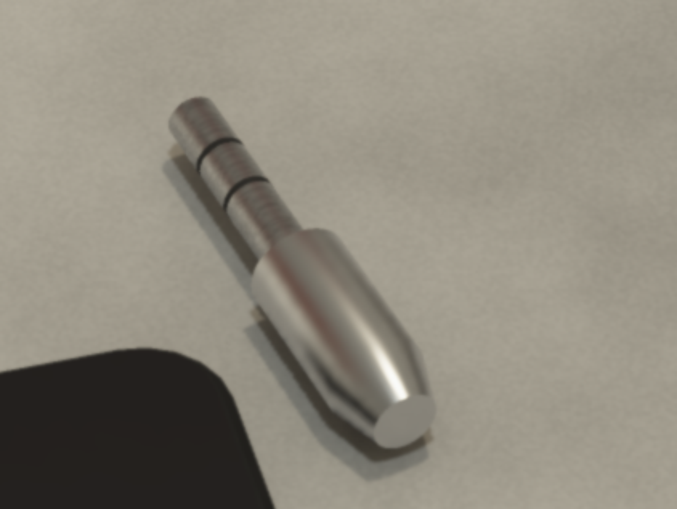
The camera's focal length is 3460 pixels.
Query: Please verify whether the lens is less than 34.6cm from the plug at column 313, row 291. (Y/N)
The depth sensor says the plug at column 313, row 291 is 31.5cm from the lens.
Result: Y
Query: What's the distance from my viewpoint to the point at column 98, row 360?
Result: Approximately 31.2cm
